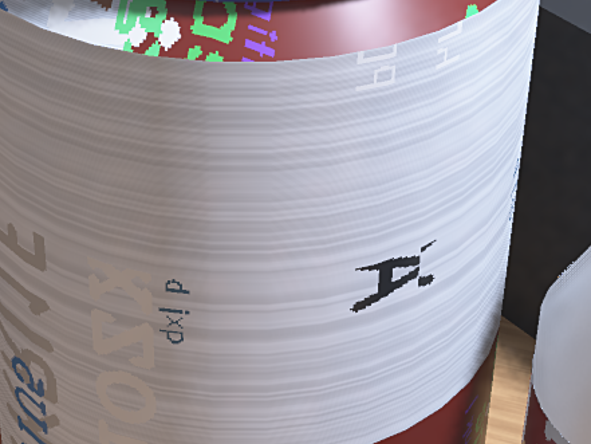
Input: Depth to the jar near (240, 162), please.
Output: 21 centimeters
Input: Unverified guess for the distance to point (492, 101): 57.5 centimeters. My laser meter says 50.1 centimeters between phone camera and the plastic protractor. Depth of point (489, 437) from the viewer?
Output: 32.9 centimeters
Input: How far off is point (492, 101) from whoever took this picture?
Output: 22.5 centimeters
